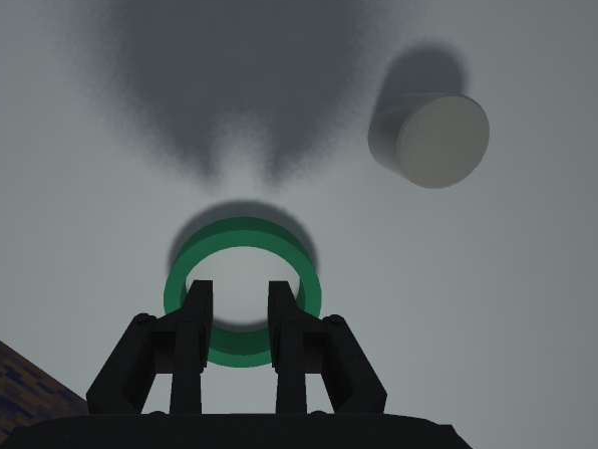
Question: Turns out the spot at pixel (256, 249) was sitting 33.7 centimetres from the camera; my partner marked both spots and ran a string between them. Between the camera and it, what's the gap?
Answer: The camera is 33.7 centimetres from the spot at pixel (256, 249).

